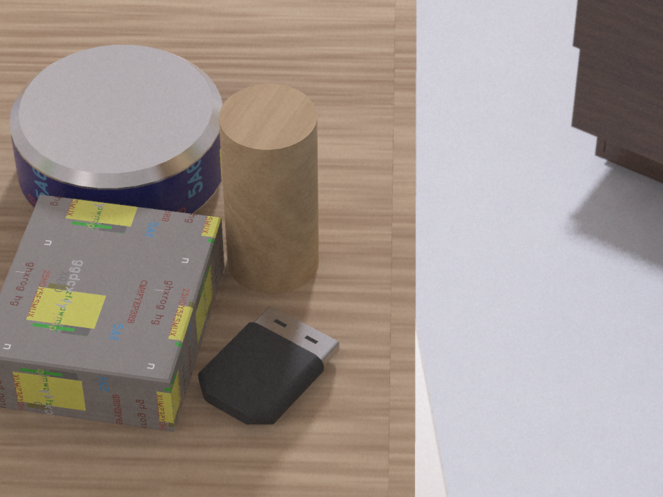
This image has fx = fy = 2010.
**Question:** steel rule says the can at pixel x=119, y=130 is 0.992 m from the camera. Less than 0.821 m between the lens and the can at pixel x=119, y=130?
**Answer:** No

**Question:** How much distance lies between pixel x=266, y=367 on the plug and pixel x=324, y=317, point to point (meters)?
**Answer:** Straight line: 0.051 m.

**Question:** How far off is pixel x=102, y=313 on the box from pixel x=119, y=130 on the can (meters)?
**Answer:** I get 0.116 m.

